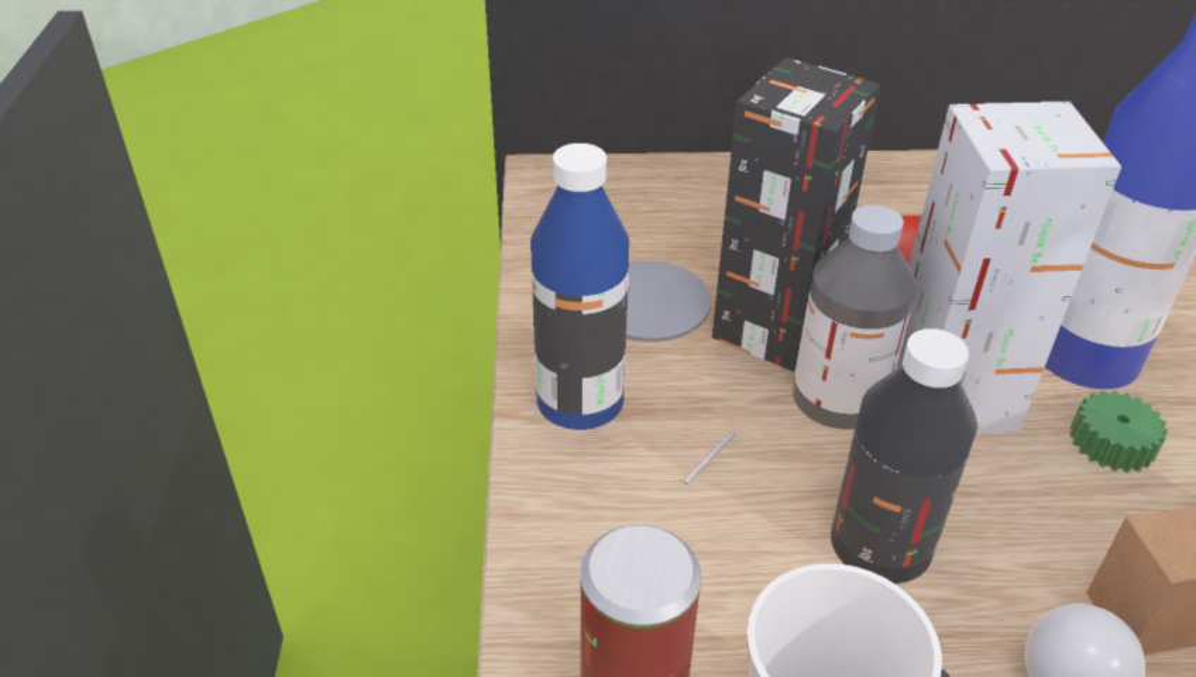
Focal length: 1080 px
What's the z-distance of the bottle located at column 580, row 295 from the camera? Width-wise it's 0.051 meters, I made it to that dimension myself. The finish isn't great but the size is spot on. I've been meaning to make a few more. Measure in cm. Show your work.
True size = 5.1 cm (your figure)
Edge pixels: (532, 287), (626, 287)
Size in pixels = 626 - 532 = 94 px
Depth = focal length × true size / size in pixels = 1080 × 5.1 / 94 = 58.6 cm
